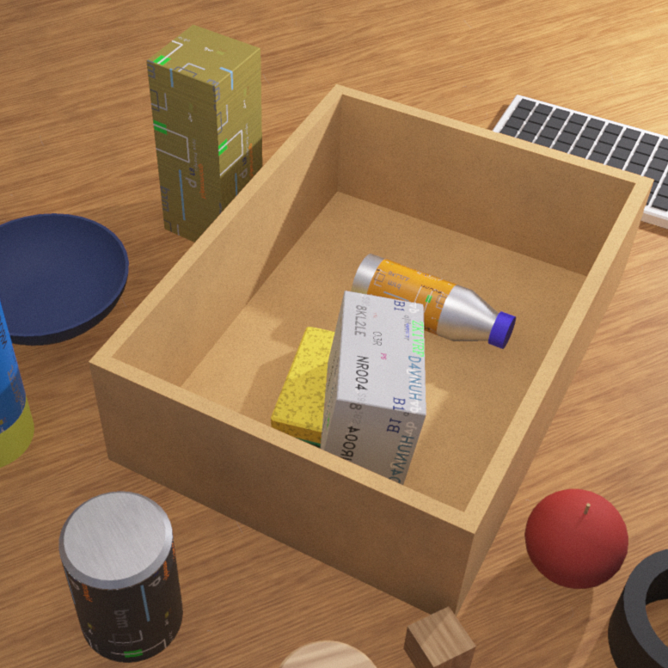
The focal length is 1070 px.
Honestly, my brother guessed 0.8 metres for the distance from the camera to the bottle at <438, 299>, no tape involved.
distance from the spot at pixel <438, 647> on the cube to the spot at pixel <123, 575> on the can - 0.219 metres.
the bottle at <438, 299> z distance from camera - 0.916 metres.
